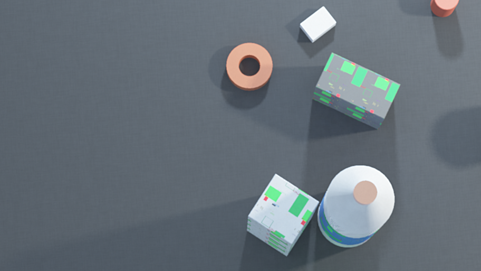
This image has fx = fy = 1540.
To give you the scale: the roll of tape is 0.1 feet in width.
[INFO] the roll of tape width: 0.1 feet.
